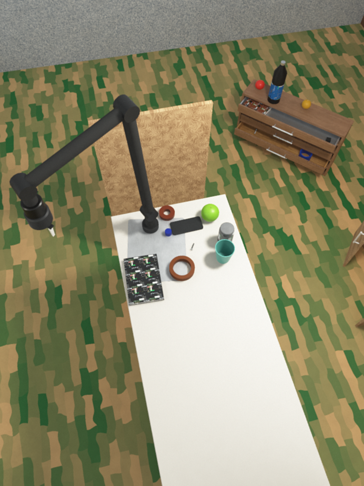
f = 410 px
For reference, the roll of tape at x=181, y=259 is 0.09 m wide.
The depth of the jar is 1.47 m.
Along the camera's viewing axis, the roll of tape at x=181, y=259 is 1.5 m out.
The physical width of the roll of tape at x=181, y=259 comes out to 0.09 m.
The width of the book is 0.12 m.
